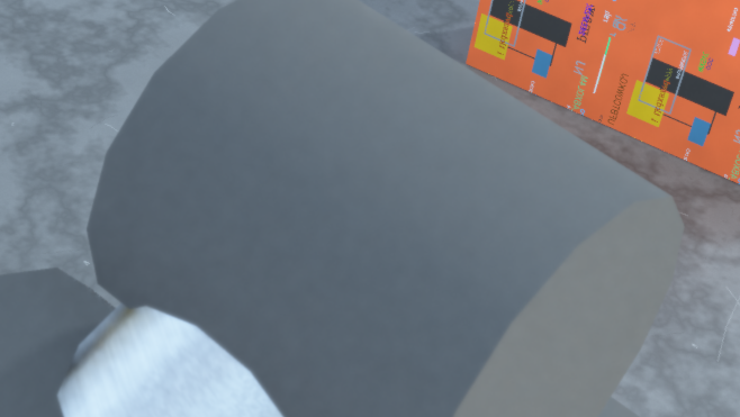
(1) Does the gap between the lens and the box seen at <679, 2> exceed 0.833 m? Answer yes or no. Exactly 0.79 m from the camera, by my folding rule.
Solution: no
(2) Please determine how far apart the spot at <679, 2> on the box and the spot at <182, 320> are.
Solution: 0.493 m
